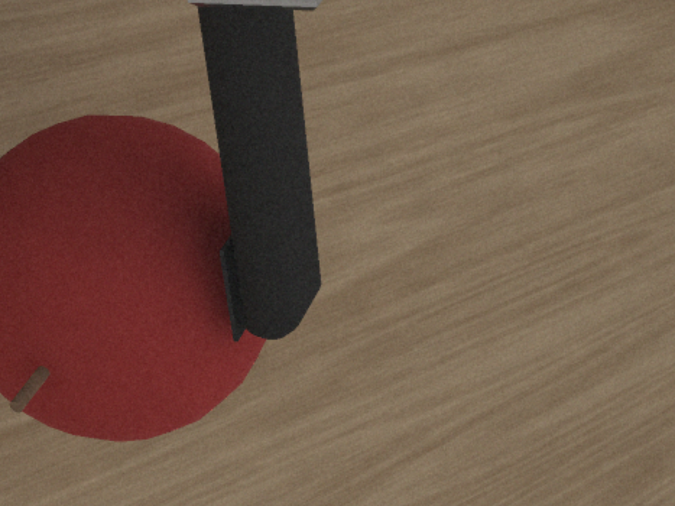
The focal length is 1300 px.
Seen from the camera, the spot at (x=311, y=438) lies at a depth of 41 cm.
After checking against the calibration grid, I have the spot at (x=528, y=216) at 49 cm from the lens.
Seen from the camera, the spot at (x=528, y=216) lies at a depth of 49 cm.
